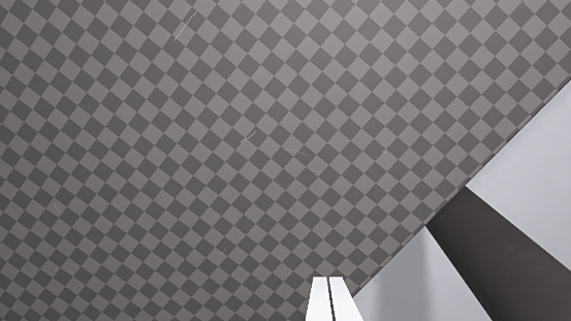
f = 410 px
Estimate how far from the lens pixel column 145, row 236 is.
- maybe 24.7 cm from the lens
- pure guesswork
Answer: Looks like 28.8 cm.
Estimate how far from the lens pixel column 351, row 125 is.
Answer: Approximately 26.1 cm.
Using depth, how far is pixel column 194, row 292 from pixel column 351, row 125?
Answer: I get 16.5 cm.
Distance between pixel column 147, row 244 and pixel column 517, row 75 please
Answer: Just about 27 cm.
